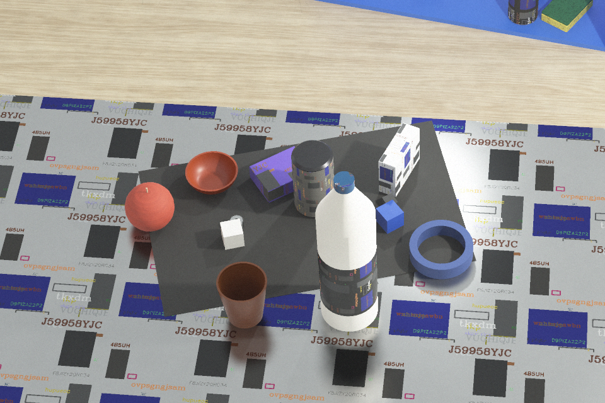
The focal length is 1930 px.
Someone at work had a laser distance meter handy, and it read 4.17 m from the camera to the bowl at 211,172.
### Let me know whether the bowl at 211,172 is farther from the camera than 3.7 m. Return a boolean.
true

